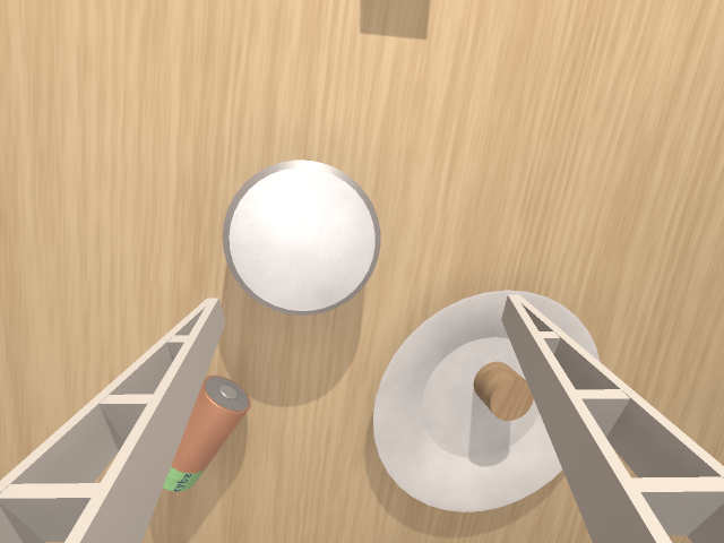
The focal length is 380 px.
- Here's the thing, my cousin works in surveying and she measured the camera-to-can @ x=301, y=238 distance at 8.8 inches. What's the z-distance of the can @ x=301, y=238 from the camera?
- 8.8 inches
